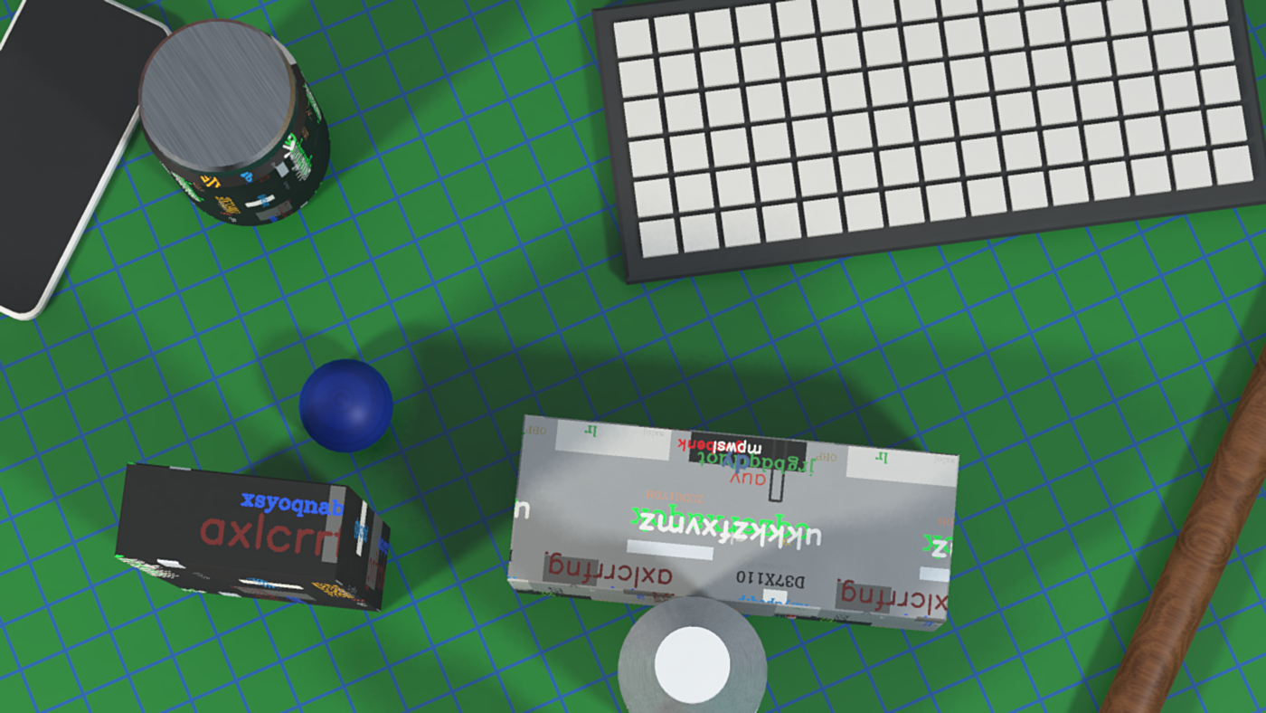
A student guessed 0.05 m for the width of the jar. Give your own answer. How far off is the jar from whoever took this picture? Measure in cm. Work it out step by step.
Real span ≈ 7.2 cm
Opposite edges: (161, 162), (307, 82)
Span in the image = √((307 − 161)² + (162 − 82)²) = 166 px
Focal length ≈ 3140 px
Distance = focal length × real span / span in the image = 3140 × 7.2 / 166 = 136.2 cm
